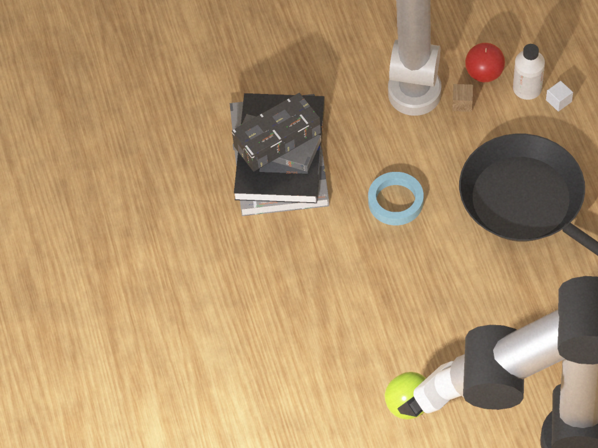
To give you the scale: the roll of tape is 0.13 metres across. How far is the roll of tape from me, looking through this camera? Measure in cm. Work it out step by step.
Actual span ≈ 13.0 cm (your figure)
Opposite edges: (368, 198), (423, 198)
Span in the image = 423 - 368 = 55 px
Focal length ≈ 1950 px
Distance = focal length × actual span / span in the image = 1950 × 13.0 / 55 = 460.9 cm
